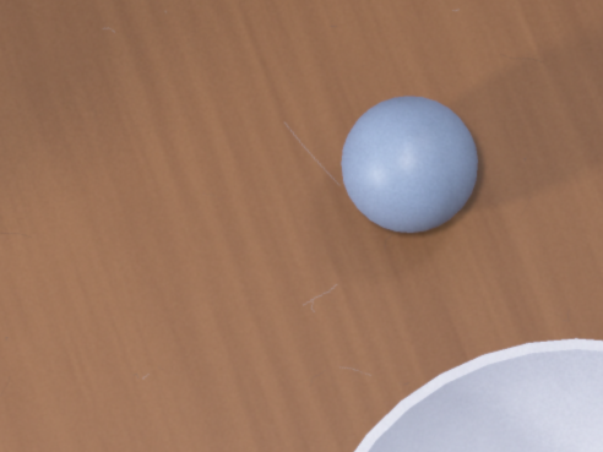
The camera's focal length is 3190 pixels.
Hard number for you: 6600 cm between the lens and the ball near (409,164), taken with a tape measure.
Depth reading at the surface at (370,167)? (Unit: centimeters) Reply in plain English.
Roughly 91.4 cm from the viewpoint.
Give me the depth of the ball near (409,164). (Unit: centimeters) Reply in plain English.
That 6600 cm doesn't fit this picture. I'd estimate 91 cm.
